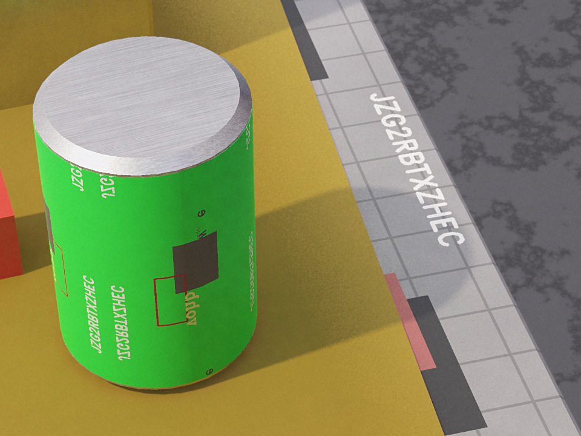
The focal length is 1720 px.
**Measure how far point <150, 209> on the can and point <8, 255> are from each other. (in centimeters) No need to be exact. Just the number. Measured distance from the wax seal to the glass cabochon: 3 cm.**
12

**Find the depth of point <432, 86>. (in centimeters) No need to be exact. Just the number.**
177

